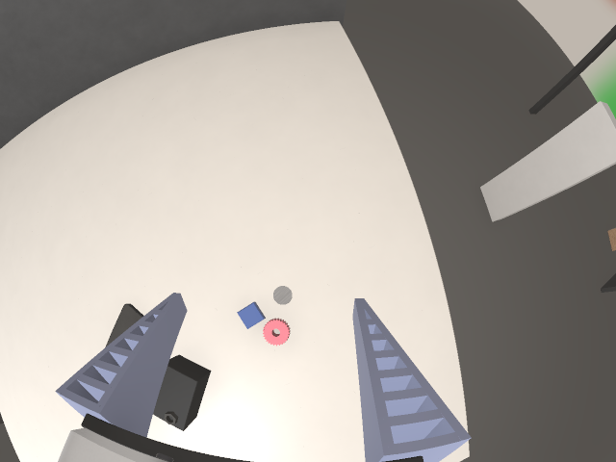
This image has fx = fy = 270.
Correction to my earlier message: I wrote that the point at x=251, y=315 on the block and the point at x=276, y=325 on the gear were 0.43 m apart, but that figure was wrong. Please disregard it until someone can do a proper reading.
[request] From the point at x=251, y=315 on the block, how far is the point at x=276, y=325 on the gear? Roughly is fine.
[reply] The segment joining the point at x=251, y=315 on the block and the point at x=276, y=325 on the gear has a length of 0.04 m.
